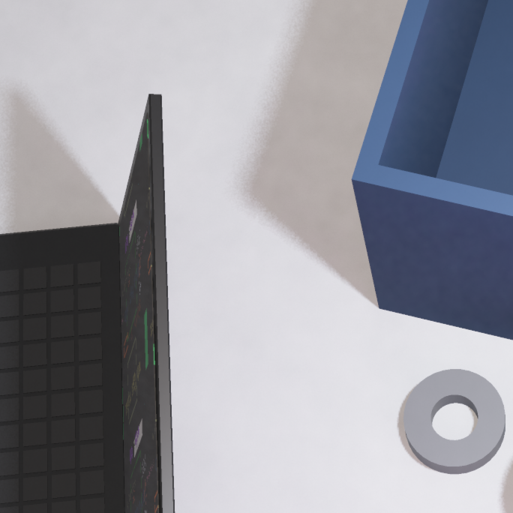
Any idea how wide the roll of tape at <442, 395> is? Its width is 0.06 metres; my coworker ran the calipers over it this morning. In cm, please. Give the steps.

Real size = 6.0 cm (from the question)
No estimate is needed, so the answer is 6.0 cm.
